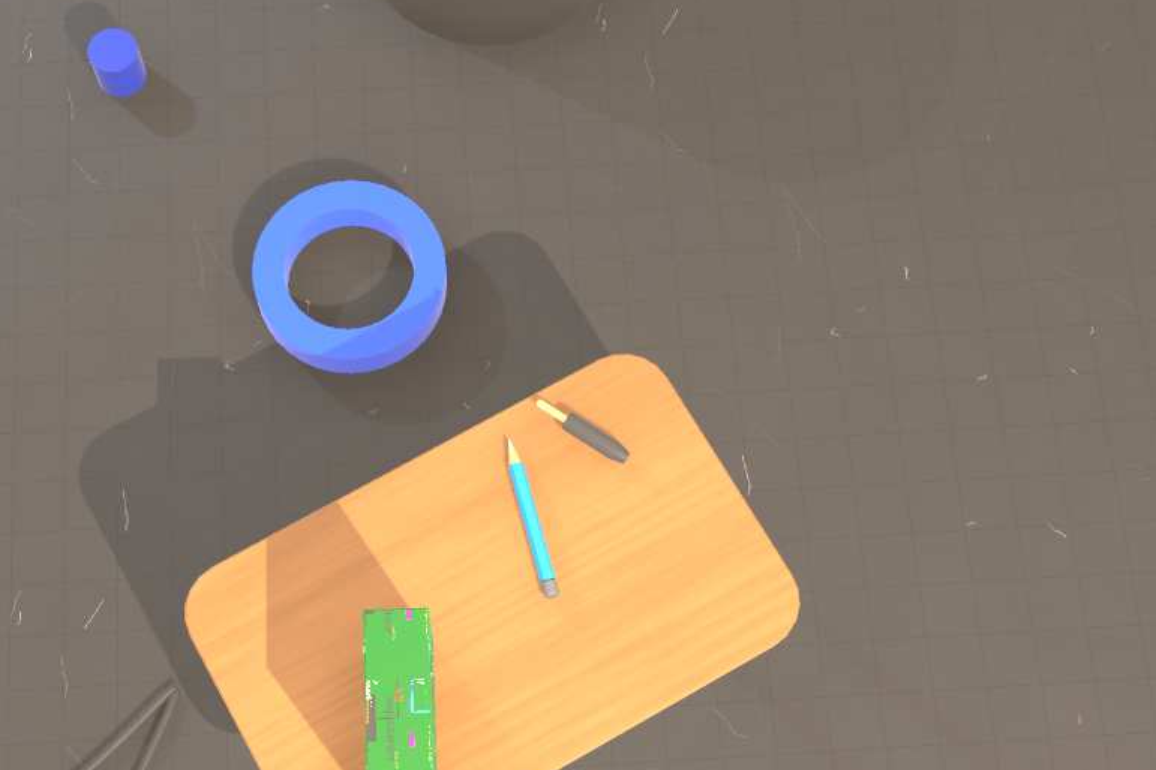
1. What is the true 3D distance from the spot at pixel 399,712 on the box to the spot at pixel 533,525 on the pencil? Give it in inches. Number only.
5.7
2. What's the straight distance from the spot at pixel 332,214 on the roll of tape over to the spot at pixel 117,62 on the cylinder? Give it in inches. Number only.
6.4
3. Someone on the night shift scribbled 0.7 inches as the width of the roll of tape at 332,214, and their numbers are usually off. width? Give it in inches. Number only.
4.4
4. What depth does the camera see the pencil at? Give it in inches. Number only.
37.8
